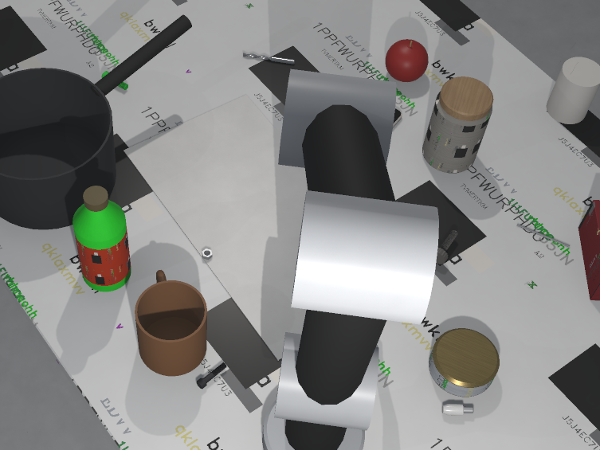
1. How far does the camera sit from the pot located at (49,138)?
Around 57.1 inches
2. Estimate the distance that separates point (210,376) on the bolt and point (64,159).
Around 16.3 inches
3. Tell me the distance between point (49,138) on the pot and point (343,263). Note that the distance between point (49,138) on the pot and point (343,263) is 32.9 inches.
32.9 inches
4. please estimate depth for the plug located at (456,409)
Around 48.6 inches
